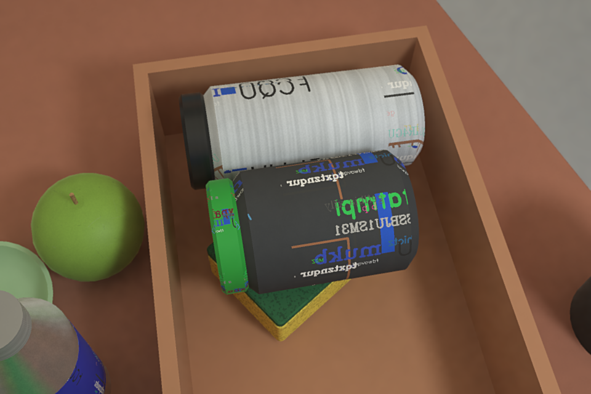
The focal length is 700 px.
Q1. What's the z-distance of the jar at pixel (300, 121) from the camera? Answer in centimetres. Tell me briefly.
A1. 41 centimetres.

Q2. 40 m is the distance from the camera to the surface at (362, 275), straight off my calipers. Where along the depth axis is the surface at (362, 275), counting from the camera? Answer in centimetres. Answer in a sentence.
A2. Roughly 39.7 centimetres. The 40 m figure must have the wrong number or unit.

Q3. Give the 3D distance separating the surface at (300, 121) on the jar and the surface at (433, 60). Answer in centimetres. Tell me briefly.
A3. Around 11.4 centimetres, point to point.

